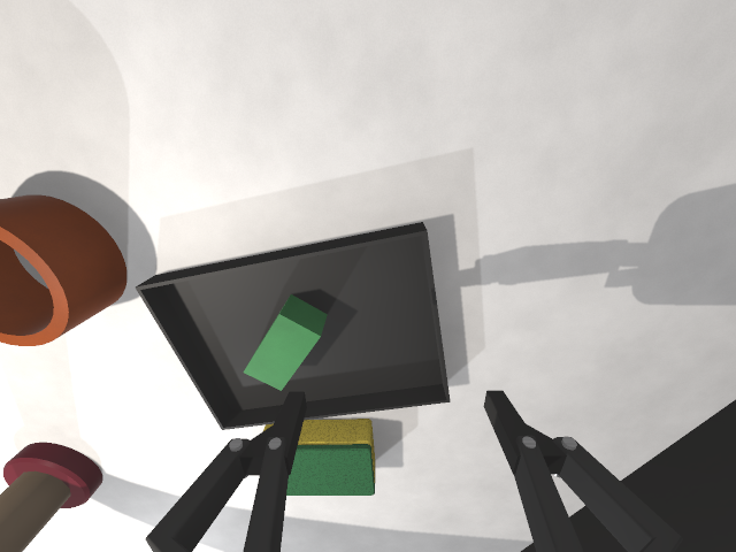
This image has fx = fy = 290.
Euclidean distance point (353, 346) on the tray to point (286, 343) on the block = 5.9 cm
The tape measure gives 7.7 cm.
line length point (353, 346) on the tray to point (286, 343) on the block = 7.7 cm
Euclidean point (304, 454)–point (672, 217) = 43.4 cm
